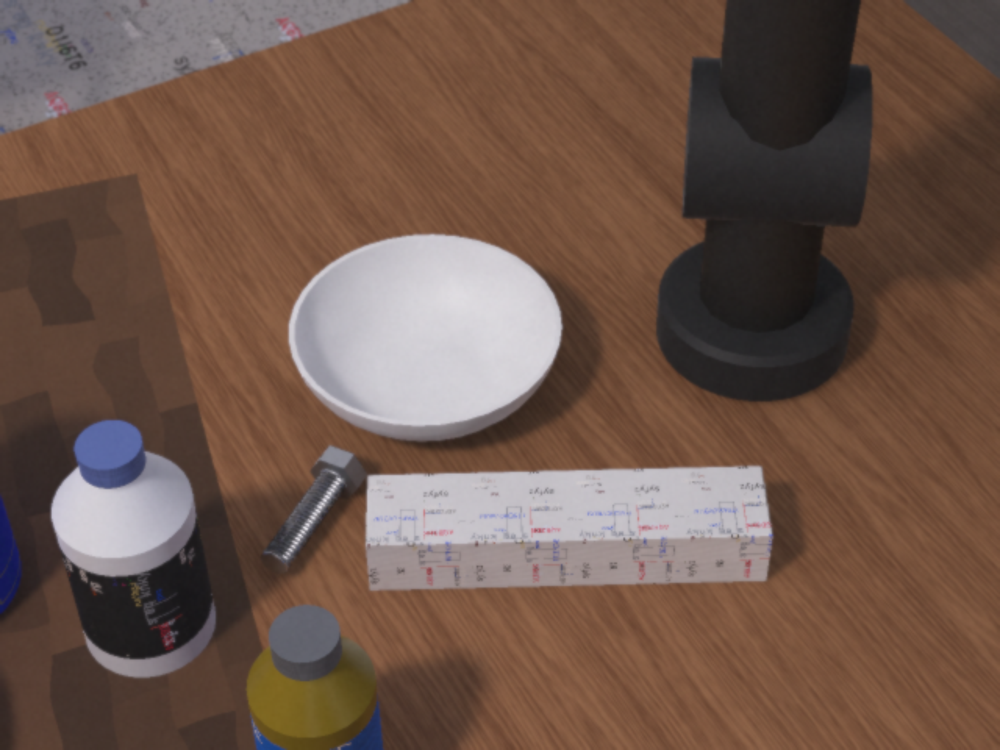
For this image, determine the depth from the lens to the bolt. That's 38.2 inches.
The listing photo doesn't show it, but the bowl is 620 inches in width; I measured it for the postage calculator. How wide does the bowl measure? Roughly 5.8 inches. The 620 inches figure must have the wrong number or unit.
